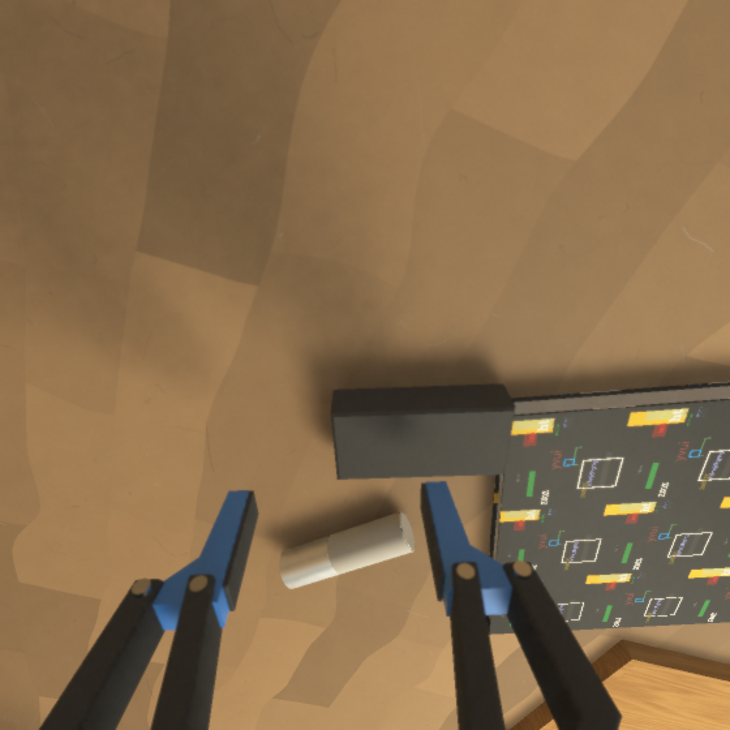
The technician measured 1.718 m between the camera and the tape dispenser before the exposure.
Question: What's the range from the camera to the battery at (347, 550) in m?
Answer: 0.197 m.

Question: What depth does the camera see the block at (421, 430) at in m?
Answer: 0.158 m.

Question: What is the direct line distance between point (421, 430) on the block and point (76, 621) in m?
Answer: 0.249 m.

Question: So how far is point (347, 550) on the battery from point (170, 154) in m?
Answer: 0.173 m.

